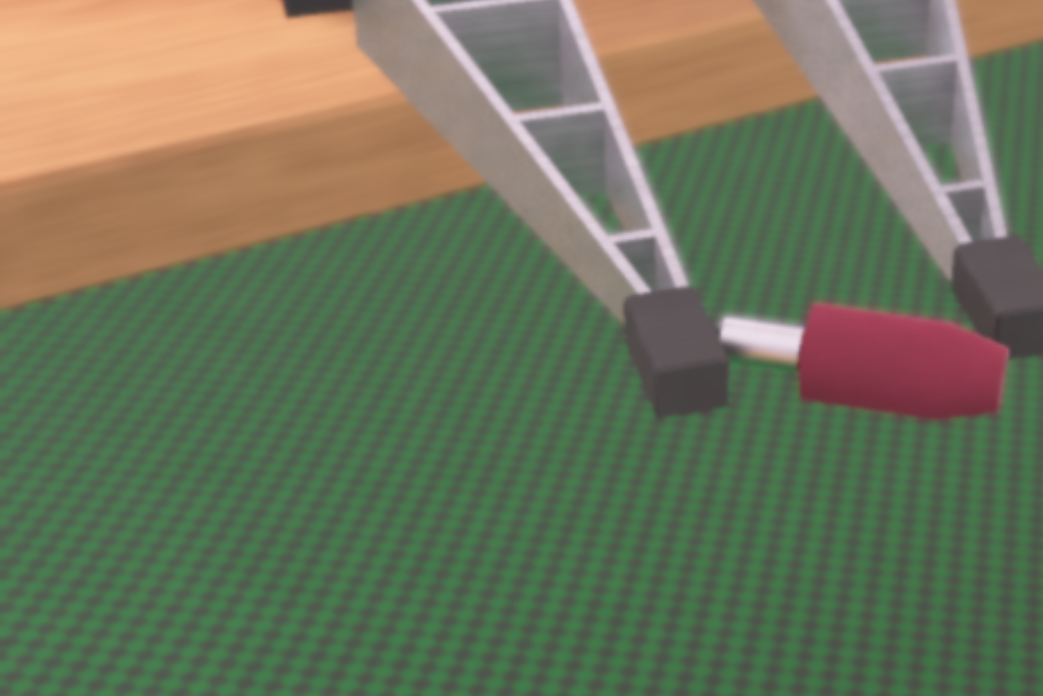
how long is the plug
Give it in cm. 3.3
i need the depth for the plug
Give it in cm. 27.7
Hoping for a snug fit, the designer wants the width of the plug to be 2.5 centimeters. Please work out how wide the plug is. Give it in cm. 1.1
